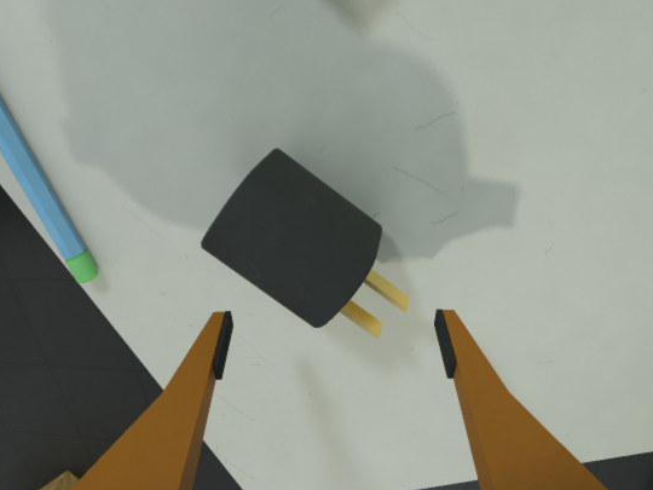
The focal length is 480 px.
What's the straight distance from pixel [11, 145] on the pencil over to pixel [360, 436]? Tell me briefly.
Roughly 17 centimeters in a straight line.
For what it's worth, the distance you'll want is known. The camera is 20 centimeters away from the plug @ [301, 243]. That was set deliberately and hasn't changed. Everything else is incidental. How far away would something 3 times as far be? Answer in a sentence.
That comes to 60 centimeters.
